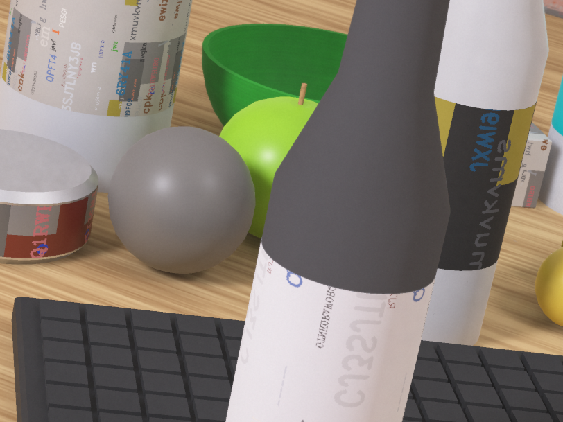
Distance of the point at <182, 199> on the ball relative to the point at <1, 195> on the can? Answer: 79 millimeters.
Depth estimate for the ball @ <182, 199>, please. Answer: 927 millimeters.
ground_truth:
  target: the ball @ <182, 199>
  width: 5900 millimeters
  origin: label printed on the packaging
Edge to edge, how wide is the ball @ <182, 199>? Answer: I think there's been a mix-up: it looks like 65 millimeters, not 5900 millimeters.
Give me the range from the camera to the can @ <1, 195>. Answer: 927 millimeters.
